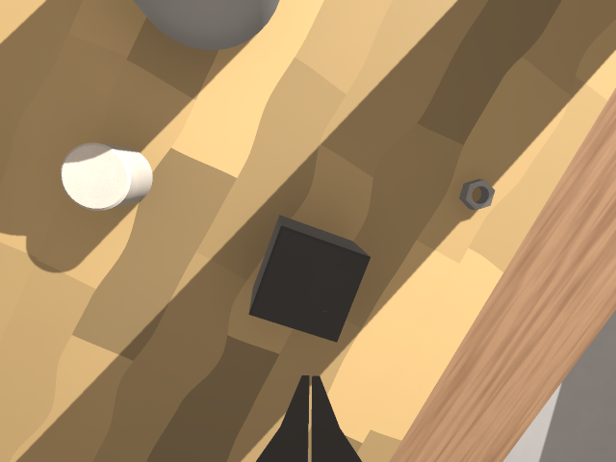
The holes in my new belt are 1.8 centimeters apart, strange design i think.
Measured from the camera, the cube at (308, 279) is 19.2 centimeters away.
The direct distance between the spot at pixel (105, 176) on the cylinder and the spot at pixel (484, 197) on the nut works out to 20.7 centimeters.
